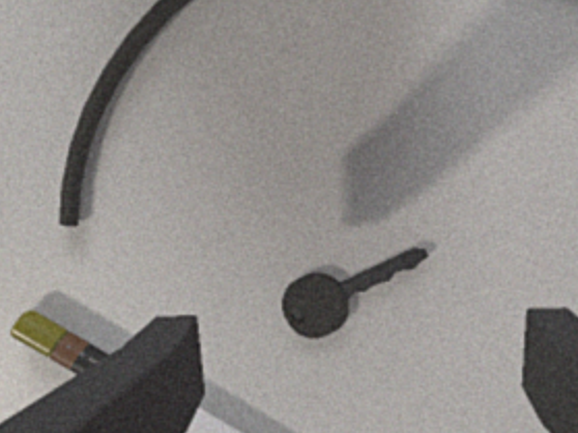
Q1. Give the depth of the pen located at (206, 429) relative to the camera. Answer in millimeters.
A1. 182 millimeters

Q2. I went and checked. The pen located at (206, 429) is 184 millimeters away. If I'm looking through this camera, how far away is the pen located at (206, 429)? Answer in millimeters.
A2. 184 millimeters

